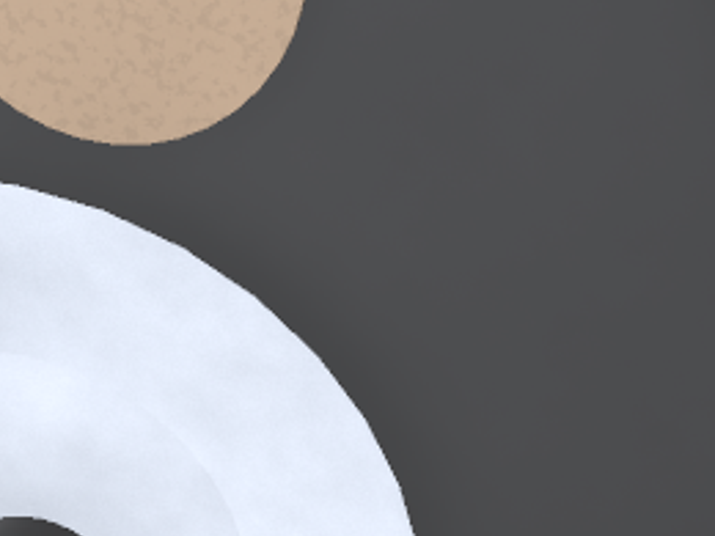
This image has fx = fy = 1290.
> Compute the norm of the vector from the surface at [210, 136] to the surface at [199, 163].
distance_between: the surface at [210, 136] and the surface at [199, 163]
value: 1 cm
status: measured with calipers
1 cm.
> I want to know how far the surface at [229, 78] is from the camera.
41.3 cm.
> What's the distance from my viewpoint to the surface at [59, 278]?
43.1 cm.
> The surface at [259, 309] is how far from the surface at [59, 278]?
6.7 cm.
